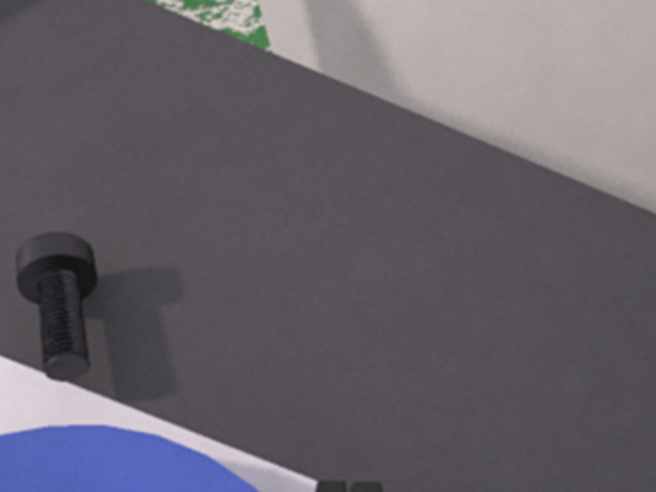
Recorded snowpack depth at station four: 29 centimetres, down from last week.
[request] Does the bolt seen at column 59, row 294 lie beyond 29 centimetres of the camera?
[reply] no
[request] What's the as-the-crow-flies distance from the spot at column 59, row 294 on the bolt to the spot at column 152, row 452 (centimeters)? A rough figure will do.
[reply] around 8 centimetres
